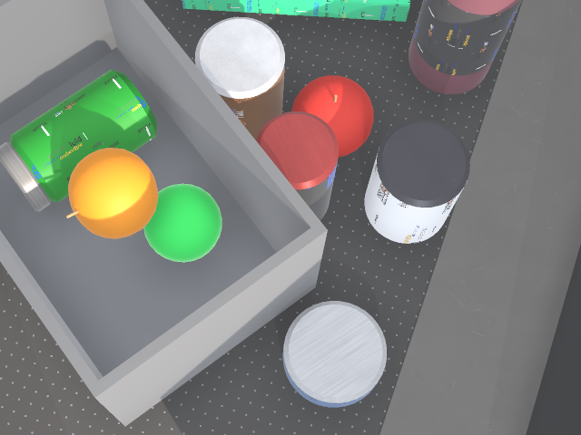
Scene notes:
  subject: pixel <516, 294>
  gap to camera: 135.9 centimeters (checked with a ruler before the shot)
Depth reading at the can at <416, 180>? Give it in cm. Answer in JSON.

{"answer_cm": 69.7}

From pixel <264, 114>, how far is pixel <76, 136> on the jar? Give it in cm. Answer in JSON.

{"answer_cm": 13.4}

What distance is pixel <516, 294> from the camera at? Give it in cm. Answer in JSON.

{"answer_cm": 135.9}

